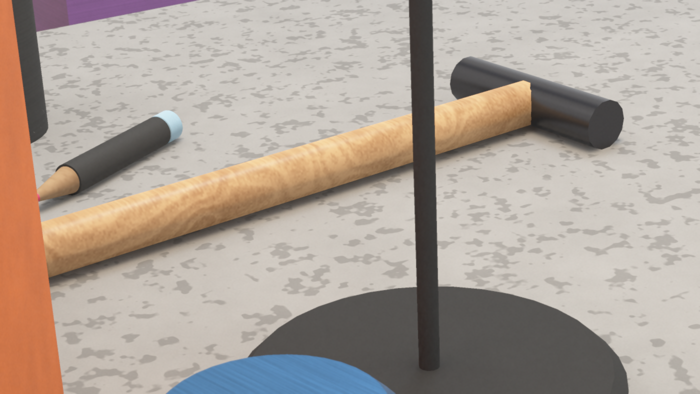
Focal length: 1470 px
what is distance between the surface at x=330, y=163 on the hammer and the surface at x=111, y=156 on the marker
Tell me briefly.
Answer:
Close to 12 cm.
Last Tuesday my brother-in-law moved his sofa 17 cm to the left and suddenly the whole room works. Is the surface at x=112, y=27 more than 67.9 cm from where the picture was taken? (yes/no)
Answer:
Yes
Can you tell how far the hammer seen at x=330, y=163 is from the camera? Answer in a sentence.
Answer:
The camera is 72.3 cm from the hammer seen at x=330, y=163.
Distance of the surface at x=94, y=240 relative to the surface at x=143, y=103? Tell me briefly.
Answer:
24.1 cm
